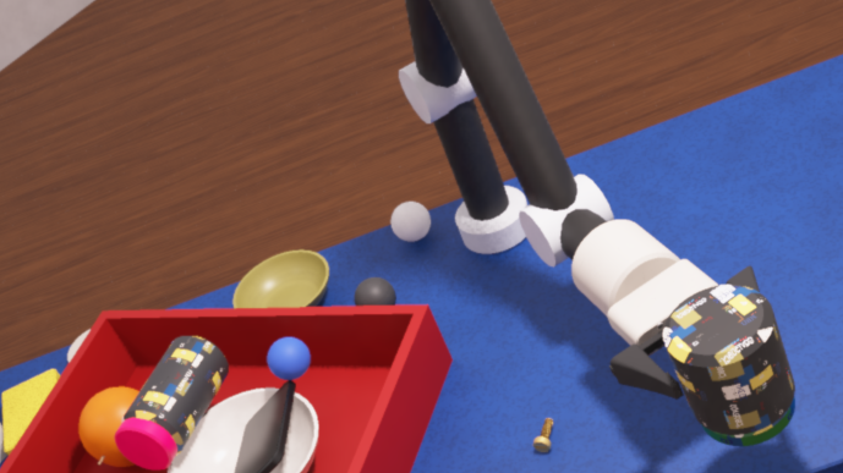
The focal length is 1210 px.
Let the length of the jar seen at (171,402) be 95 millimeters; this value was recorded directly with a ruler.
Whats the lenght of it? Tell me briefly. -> 95 millimeters, going by the figure you gave.
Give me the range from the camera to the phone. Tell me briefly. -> 762 millimeters.
